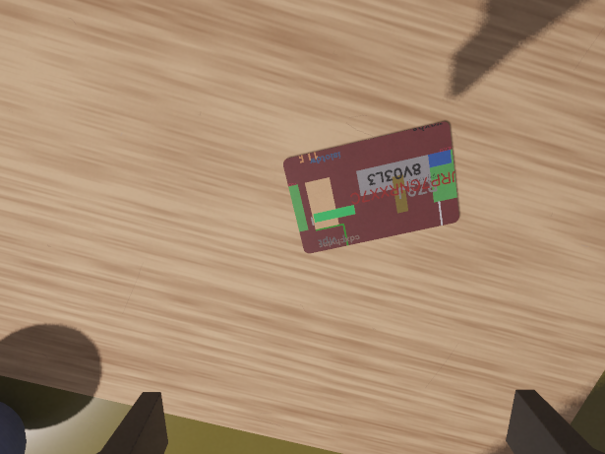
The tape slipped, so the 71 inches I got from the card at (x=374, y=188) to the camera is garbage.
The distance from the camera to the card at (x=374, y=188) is 8 inches.
